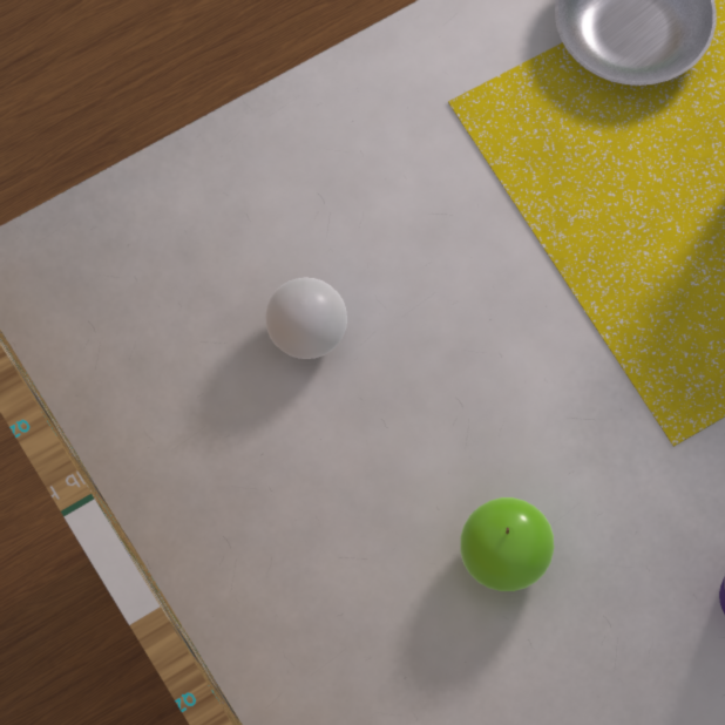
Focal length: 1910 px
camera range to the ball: 5 ft.
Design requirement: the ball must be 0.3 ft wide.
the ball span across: 0.2 ft.
